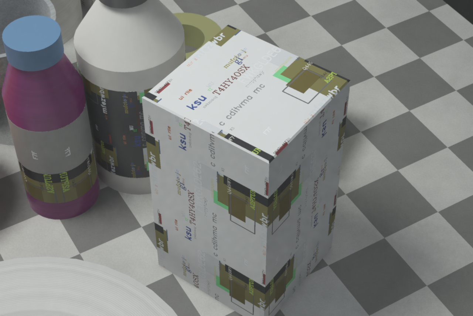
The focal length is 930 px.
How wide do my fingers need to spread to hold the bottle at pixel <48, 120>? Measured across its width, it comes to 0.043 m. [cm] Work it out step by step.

Real size = 4.3 cm (given)
Answer: 4.3 cm
